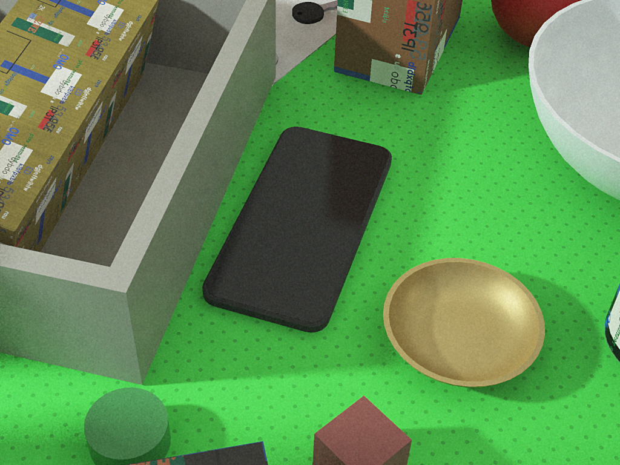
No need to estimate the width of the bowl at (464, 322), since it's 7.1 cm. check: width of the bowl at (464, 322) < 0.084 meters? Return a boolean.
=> true
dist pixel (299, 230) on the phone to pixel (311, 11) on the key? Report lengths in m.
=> about 0.187 meters
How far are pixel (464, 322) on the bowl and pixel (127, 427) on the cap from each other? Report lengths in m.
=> about 0.158 meters
